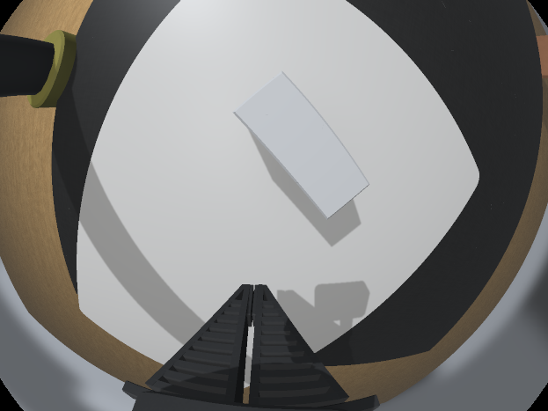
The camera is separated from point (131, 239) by 15.9 cm.
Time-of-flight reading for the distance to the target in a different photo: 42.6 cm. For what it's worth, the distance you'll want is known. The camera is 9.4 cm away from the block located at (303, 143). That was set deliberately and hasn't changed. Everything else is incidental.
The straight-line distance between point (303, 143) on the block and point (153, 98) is 12 cm.
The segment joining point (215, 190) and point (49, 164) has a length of 158.4 cm.
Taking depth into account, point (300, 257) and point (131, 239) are 16.1 cm apart.
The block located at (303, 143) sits 9.4 cm from the camera.
